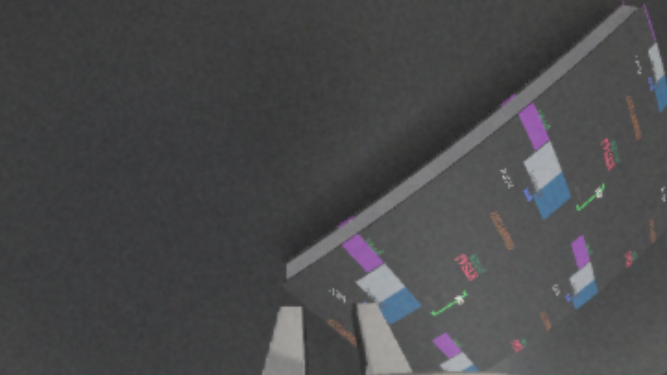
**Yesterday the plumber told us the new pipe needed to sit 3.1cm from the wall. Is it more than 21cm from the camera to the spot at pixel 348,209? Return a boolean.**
false

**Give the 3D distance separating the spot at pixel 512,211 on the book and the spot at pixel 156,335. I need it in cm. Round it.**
That's roughly 21cm.

